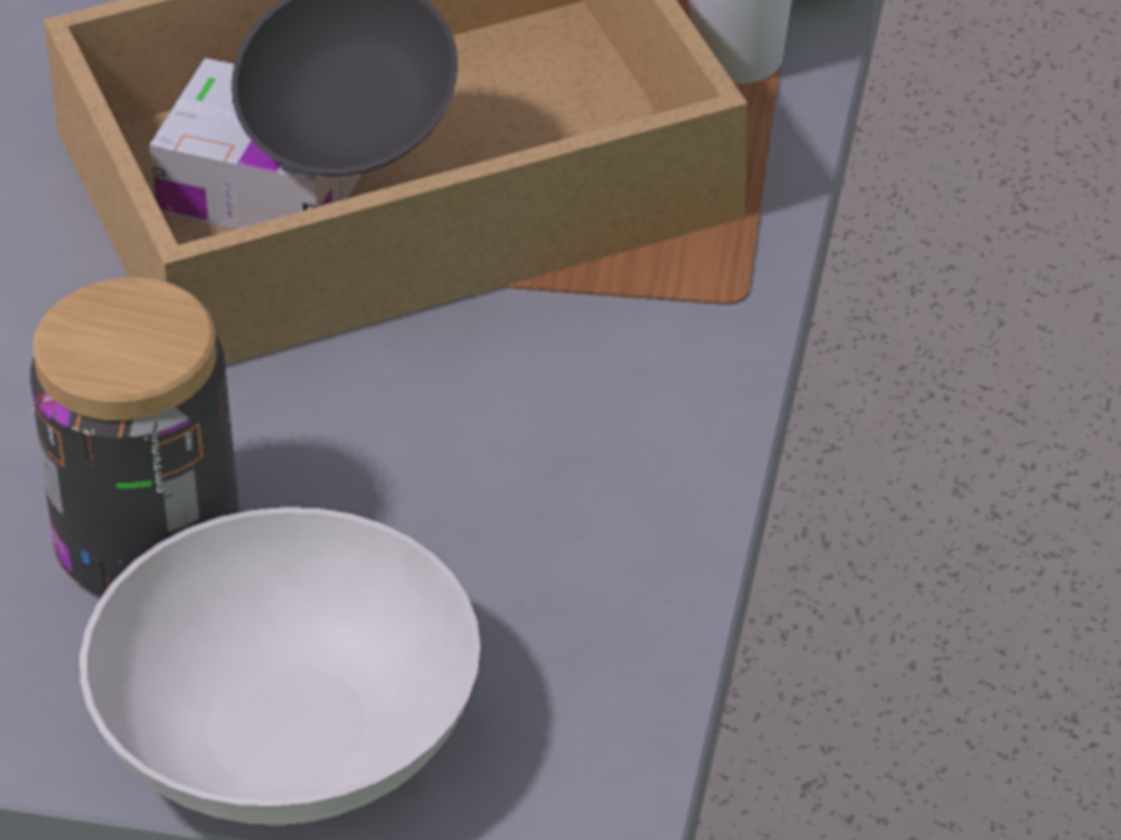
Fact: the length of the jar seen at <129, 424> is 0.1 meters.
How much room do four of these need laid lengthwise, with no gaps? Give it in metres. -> 0.4
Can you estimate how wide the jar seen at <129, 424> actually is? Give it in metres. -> 0.07
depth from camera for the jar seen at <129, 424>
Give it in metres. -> 1.45
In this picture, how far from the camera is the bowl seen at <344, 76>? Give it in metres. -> 1.65
